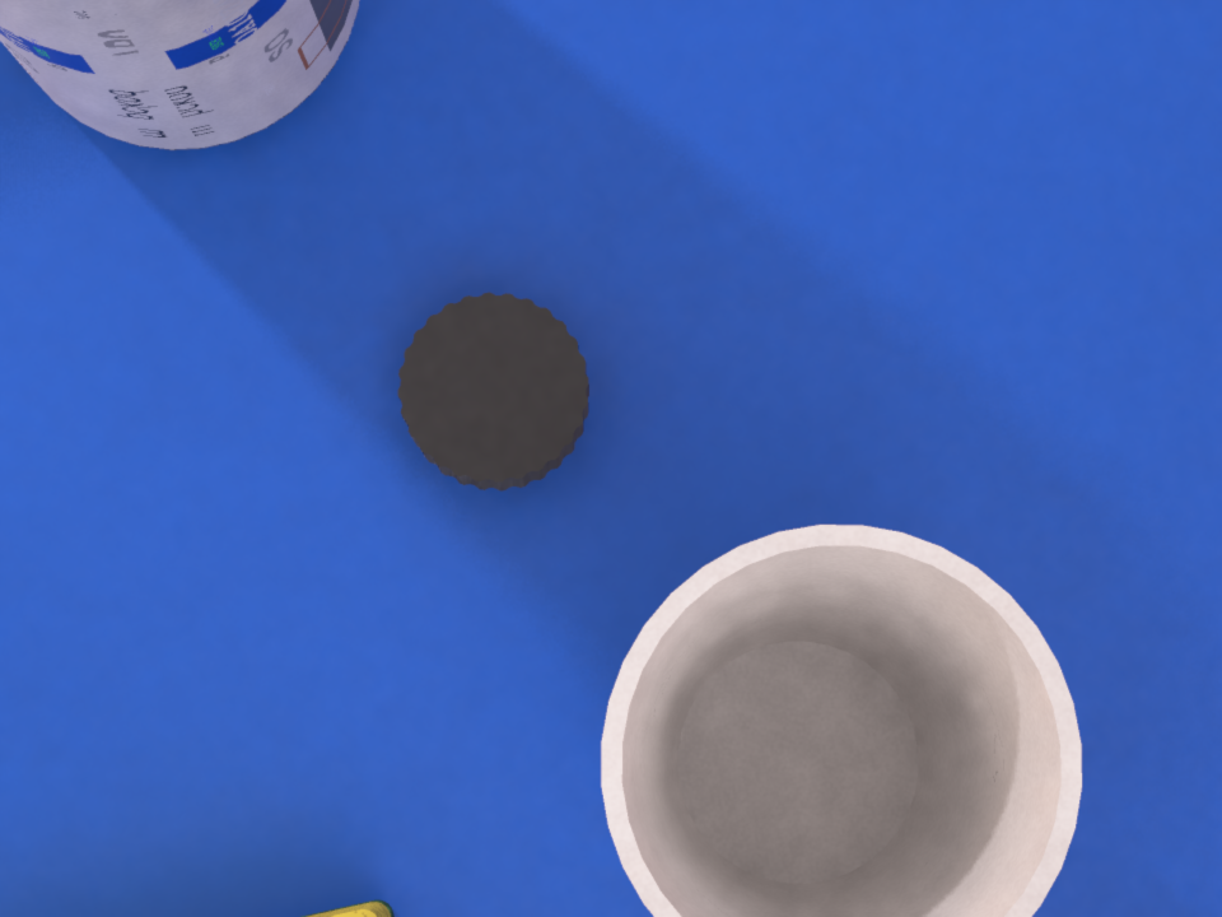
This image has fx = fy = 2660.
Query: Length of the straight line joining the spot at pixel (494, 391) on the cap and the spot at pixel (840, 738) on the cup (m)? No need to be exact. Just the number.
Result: 0.09
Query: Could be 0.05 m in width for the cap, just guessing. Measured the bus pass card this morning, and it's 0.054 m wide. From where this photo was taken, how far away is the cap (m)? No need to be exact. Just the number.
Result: 0.47
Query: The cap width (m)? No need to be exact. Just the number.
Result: 0.03
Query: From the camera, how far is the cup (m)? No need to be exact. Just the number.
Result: 0.47
